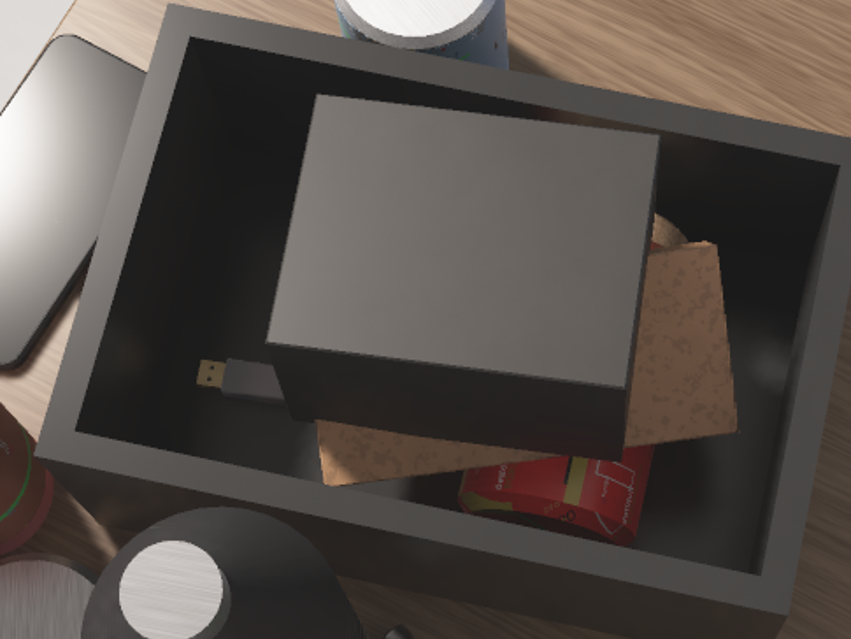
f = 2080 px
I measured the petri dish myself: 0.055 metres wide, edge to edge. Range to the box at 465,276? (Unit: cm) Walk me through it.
Physical size ≈ 13.6 cm
Edge pixels: (284, 253), (641, 298)
Apparent size = √((641 − 284)² + (298 − 253)²) = 360 px
Depth = focal length × physical size ÷ apparent size = 2080 × 13.6 ÷ 360 = 78.6 cm
